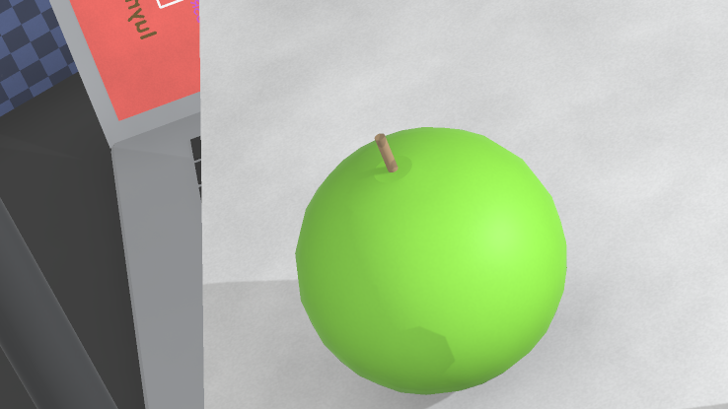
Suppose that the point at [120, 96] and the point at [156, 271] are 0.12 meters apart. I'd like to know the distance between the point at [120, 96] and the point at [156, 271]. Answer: 0.12 meters
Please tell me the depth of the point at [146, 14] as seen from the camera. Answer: roughly 1.26 meters
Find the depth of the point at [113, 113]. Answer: roughly 1.273 meters
